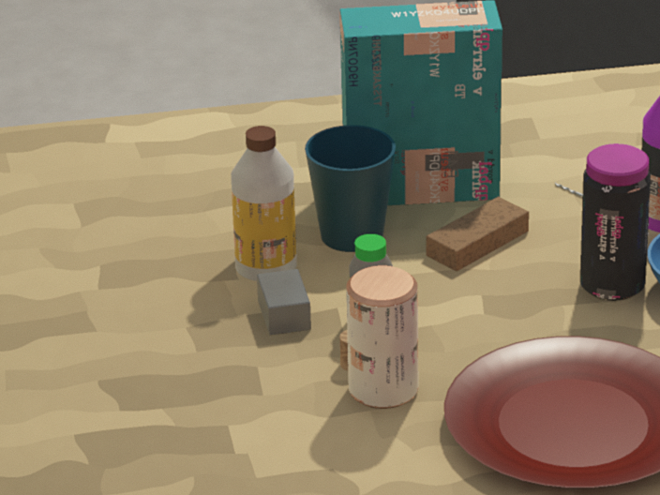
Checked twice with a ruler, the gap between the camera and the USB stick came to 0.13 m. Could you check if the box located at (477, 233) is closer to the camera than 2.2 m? no
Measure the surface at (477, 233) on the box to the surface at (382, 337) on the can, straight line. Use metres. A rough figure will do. about 0.3 m
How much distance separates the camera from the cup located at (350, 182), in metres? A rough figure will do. about 2.7 m
